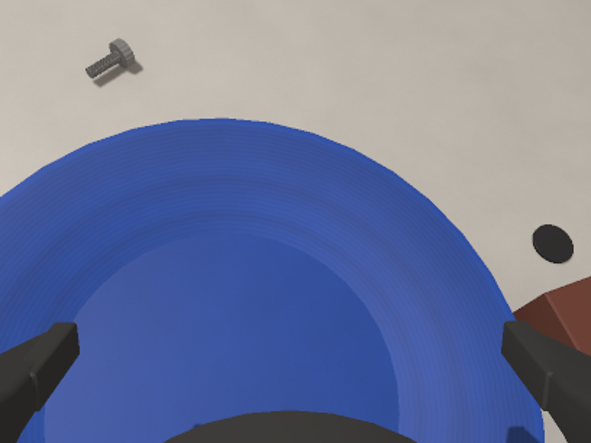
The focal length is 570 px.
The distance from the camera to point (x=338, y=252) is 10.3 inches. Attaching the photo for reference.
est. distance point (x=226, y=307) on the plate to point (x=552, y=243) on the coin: 6.5 inches
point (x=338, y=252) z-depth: 10.3 inches
